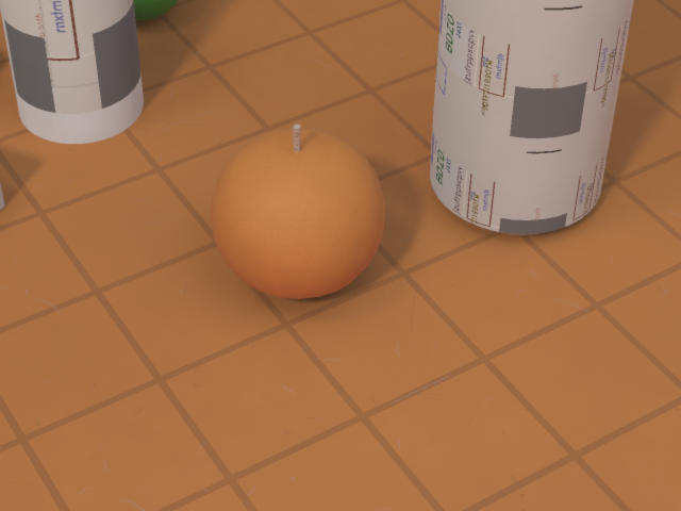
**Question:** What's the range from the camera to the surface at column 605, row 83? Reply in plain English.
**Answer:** It's 499 millimeters away.

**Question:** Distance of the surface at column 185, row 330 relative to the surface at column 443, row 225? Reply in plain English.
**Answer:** I'd say 107 millimeters.

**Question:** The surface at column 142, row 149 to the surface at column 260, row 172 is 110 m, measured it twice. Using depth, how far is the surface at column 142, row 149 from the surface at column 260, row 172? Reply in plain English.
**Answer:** I think there's been a mix-up: it looks like 107 millimeters, not 110 m.

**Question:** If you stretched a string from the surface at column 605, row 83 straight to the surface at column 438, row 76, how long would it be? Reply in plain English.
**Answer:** roughly 59 millimeters

